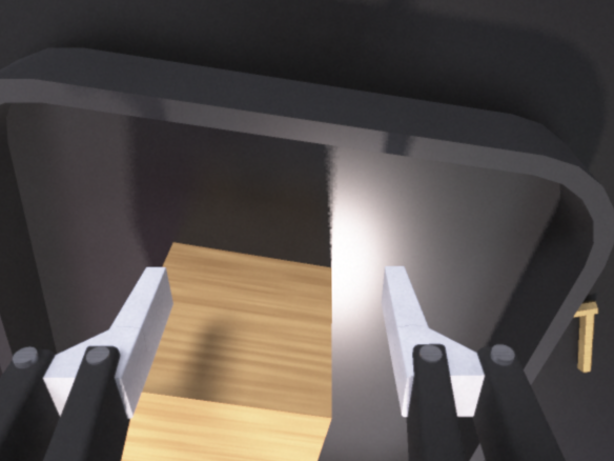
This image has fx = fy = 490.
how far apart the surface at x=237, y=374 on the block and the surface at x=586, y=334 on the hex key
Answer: 15.7 cm
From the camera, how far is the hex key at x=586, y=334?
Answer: 21.5 cm
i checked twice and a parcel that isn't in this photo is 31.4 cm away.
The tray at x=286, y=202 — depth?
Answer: 18.5 cm
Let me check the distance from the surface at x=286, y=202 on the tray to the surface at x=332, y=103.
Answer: 4.8 cm
